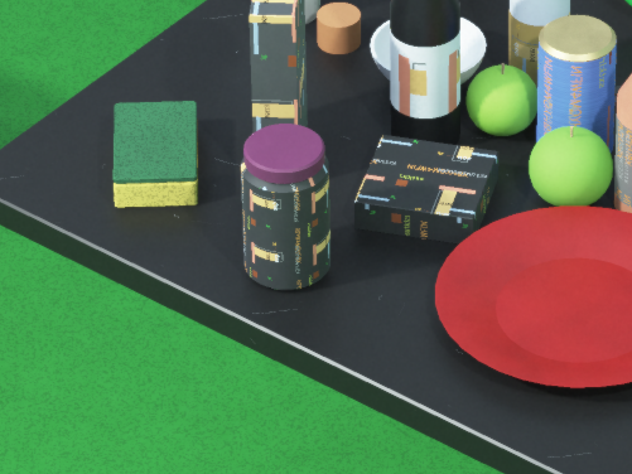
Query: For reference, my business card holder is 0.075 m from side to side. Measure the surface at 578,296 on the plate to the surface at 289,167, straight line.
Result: They're about 0.3 m apart.
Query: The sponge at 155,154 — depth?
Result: Estimated at 3.7 m.
